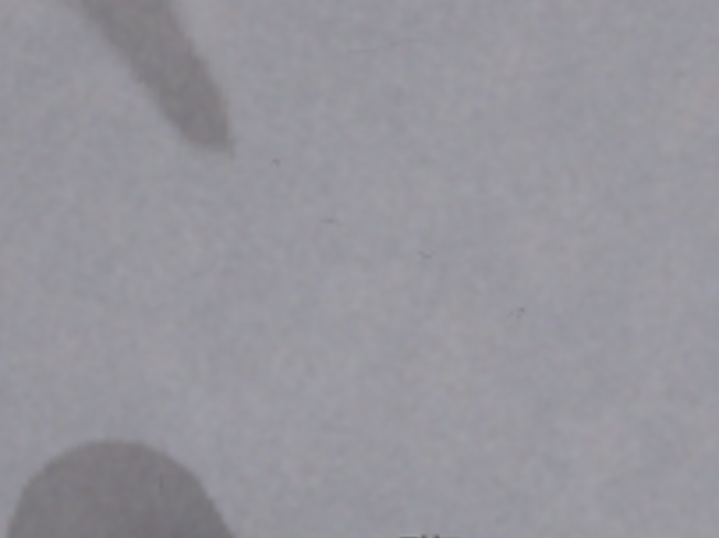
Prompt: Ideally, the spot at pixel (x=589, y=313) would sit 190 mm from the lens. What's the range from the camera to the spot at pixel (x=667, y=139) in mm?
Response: 225 mm.

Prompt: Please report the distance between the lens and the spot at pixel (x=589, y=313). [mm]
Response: 220 mm.

